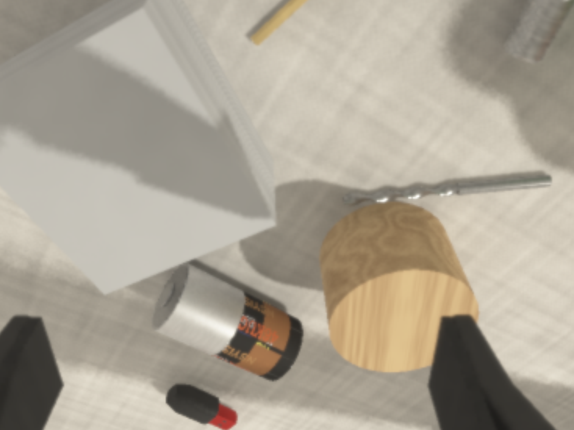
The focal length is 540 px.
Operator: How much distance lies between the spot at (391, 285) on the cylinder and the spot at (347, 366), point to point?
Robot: 8.9 centimeters
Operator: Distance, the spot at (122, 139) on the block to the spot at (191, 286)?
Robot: 6.7 centimeters
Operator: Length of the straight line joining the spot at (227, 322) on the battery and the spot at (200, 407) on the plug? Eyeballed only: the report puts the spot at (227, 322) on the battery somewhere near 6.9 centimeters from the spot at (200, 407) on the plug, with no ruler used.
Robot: 7 centimeters
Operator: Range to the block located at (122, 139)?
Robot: 12.7 centimeters
